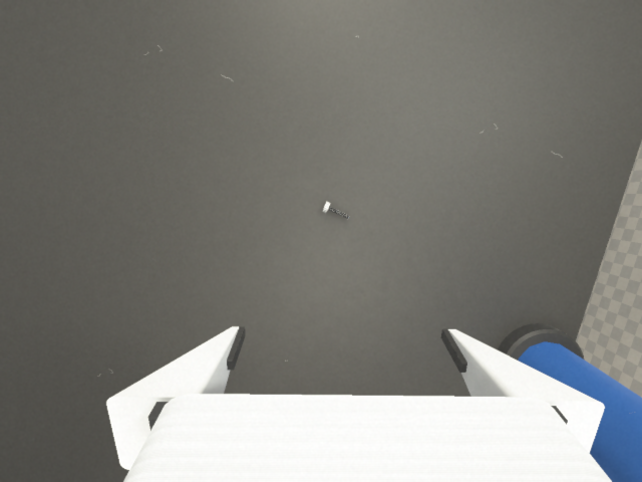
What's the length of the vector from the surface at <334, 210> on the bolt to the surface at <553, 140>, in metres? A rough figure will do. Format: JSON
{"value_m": 0.24}
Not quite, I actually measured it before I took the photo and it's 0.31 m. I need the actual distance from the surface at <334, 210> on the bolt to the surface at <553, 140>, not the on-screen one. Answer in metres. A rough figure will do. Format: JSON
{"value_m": 0.31}
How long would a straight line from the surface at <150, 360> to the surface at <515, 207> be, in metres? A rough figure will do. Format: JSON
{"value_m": 0.56}
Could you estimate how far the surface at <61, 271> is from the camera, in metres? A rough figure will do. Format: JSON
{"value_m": 0.51}
